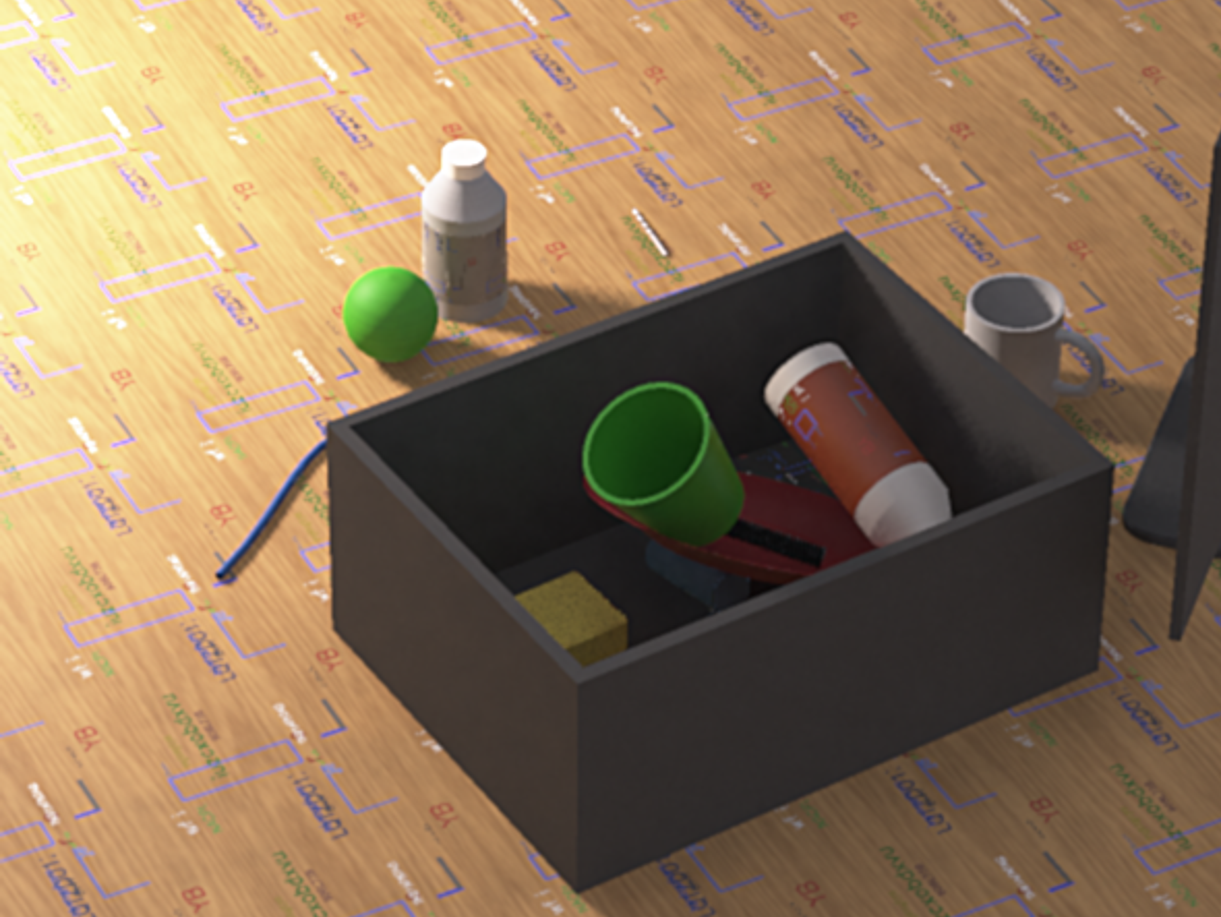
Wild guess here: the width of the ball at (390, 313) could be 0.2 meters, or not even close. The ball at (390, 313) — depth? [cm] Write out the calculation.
Actual size ≈ 6.4 cm
Endpoints: (344, 314), (437, 314)
Size in pixels = 437 − 344 = 93 px
Focal length ≈ 5270 px
Depth = focal length × actual size / size in pixels = 5270 × 6.4 / 93 = 362.7 cm
